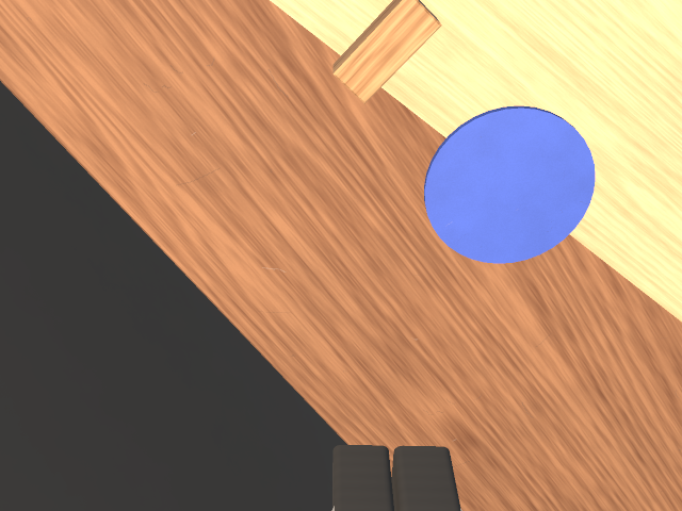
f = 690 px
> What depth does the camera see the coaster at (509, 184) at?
38.2 cm
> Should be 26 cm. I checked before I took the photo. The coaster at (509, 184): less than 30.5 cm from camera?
yes
